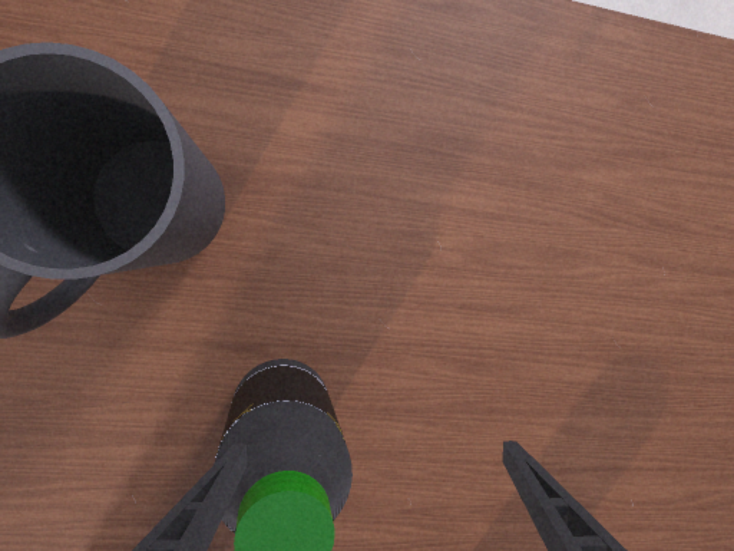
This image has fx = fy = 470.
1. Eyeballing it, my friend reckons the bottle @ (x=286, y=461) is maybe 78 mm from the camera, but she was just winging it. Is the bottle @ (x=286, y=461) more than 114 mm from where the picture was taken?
Yes.
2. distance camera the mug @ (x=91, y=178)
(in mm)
225 mm.
